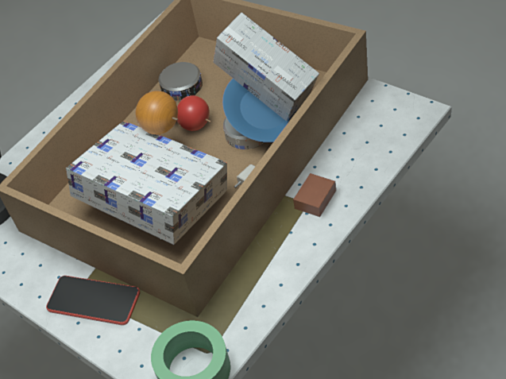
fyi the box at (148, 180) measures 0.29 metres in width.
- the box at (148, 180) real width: 0.29 metres
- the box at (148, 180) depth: 1.75 metres
